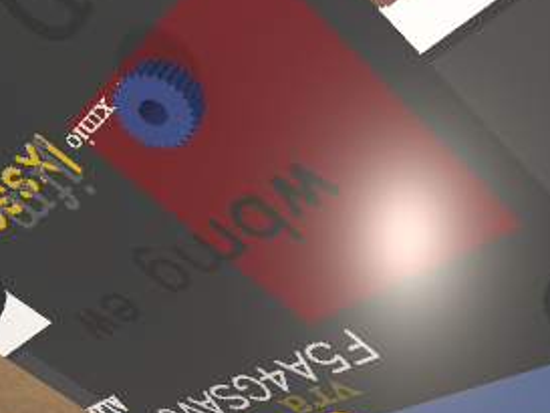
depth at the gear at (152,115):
164 mm
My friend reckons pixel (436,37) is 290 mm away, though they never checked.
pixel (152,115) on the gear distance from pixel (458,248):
101 mm
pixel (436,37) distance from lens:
135 mm
